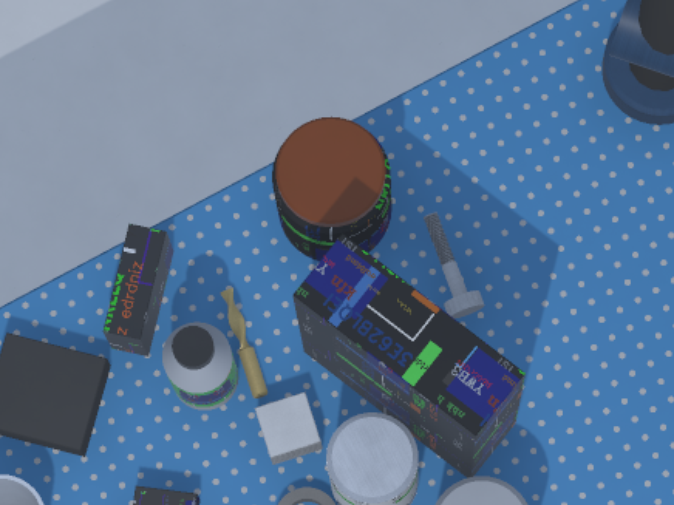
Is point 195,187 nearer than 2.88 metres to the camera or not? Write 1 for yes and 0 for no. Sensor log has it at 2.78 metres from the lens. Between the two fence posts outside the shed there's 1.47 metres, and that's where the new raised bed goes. 1
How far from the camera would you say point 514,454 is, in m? 2.08 metres
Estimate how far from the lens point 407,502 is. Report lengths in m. 2.04 metres
